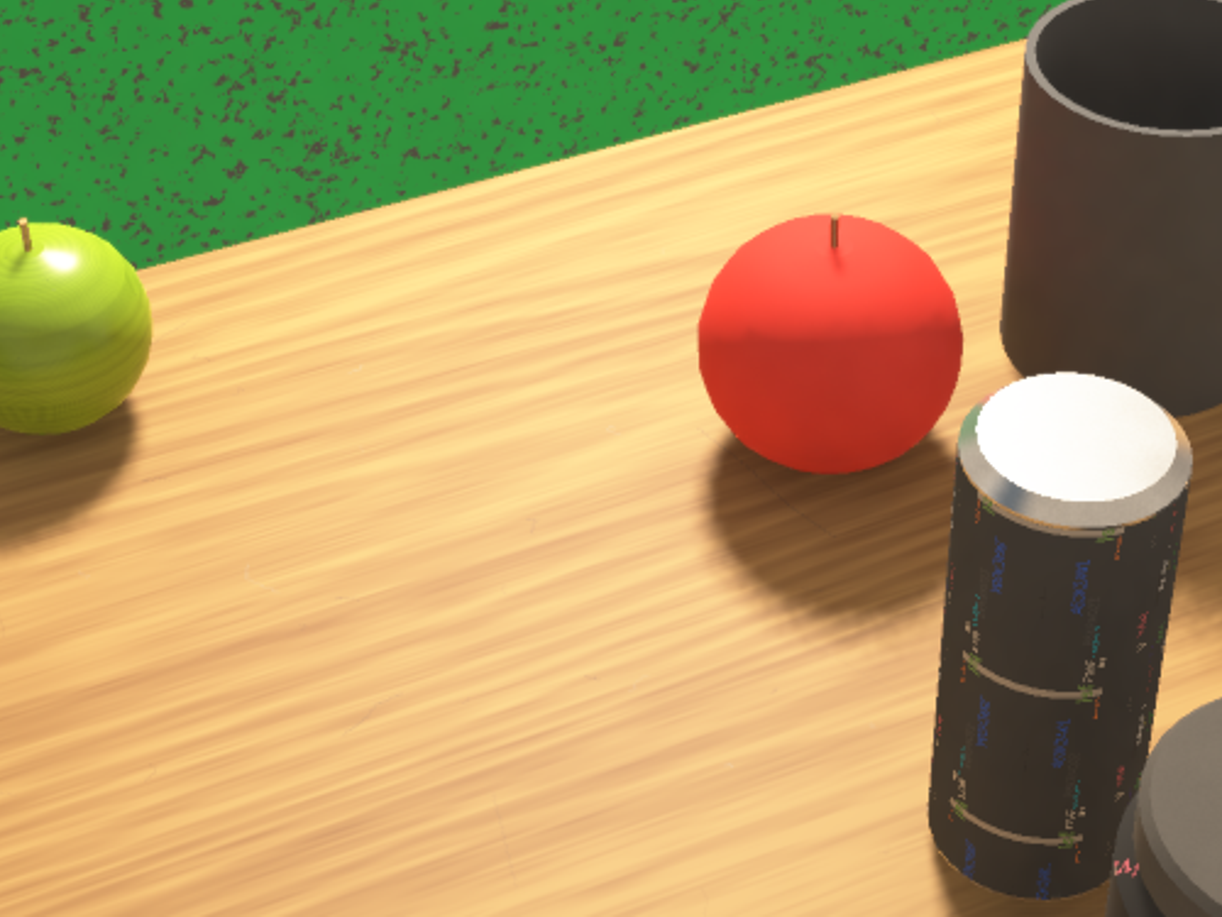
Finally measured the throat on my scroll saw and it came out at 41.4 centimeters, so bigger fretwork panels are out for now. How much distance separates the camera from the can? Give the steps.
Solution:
Actual size ≈ 5.1 cm
Opposite edges: (944, 621), (1162, 652)
Size in the image = √((1162 - 944)² + (652 - 621)²) = 220 px
Focal length ≈ 2680 px
Distance = focal length × actual size / size in the image = 2680 × 5.1 / 220 = 62.1 cm
